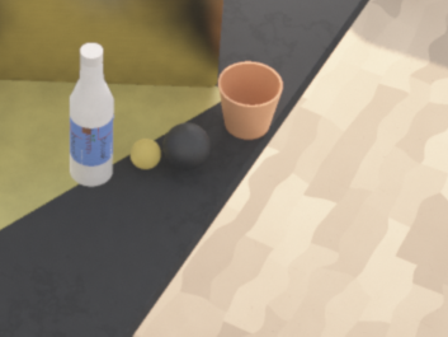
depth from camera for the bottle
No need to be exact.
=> 2.6m
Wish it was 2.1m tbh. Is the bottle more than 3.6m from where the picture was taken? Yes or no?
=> No
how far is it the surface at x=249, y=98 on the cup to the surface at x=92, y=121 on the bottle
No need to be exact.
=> 0.3m
